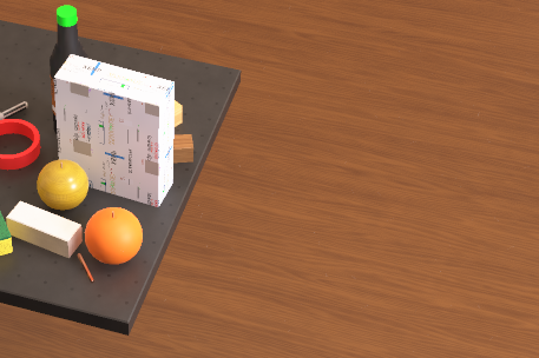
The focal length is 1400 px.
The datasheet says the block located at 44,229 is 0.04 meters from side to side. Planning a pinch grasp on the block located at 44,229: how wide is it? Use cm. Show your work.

Actual span = 4.0 cm (your figure)
No estimate is needed, so the answer is 4.0 cm.
